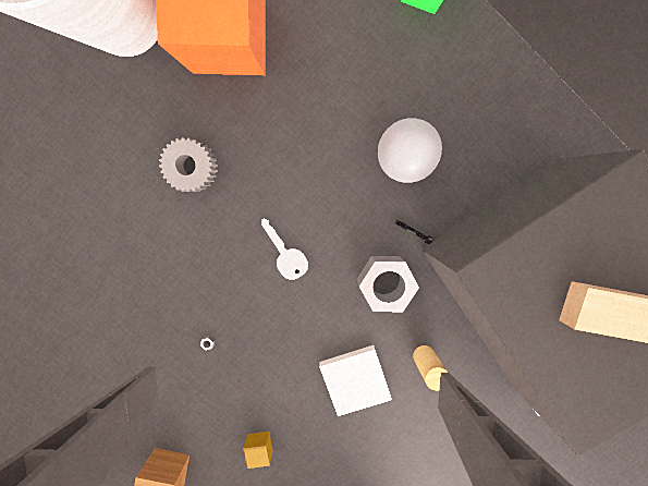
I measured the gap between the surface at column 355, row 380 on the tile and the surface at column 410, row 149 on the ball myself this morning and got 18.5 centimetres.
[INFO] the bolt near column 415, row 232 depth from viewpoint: 26 centimetres
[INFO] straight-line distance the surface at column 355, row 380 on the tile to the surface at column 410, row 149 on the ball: 18.5 centimetres
